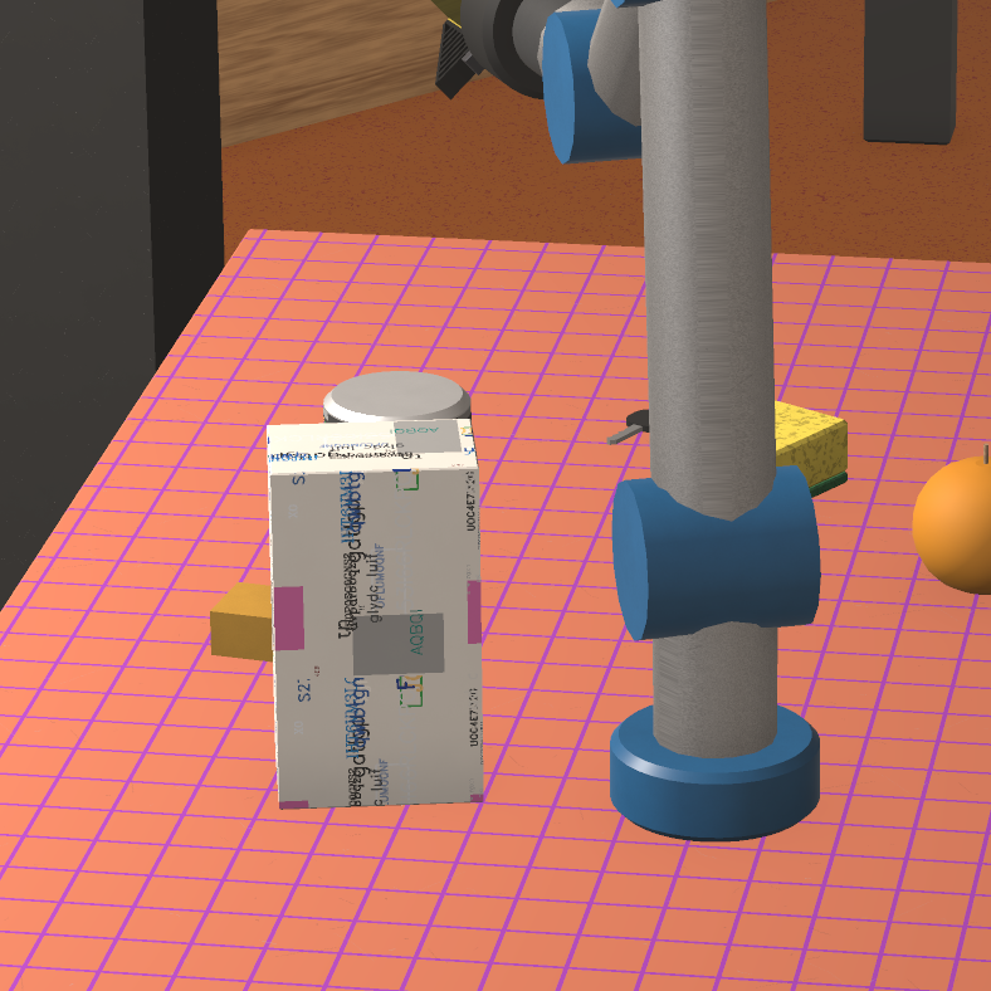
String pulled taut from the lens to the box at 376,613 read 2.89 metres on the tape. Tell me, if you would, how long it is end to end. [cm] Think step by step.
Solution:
Depth: about 289.0 cm (your figure)
Endpoints: (371, 421), (382, 806)
Size in the image = sqrt((382 - 371)^2 + (806 - 421)^2) = 385 px
Focal length: about 6190 px
Actual size = depth * size in the image / focal length = 289.0 * 385 / 6190 = 18.0 cm
